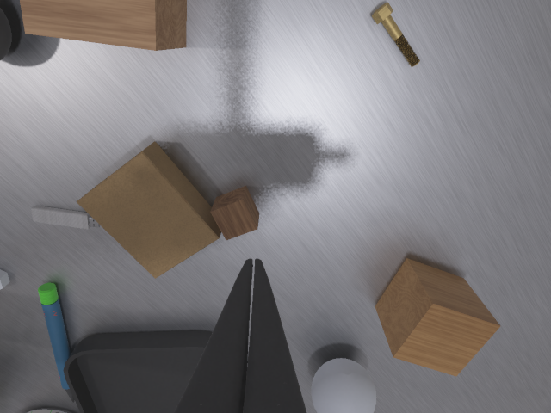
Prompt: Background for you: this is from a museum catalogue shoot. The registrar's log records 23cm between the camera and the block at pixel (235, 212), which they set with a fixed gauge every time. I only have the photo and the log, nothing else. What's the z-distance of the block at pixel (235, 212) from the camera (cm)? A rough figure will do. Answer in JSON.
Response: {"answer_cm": 23}

